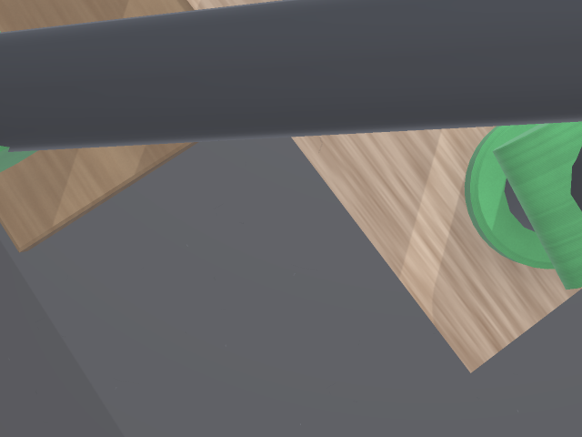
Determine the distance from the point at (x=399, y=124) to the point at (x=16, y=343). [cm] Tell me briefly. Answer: Roughly 124.7cm in a straight line.
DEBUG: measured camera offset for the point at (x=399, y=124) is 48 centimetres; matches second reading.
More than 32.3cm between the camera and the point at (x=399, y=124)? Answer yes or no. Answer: yes
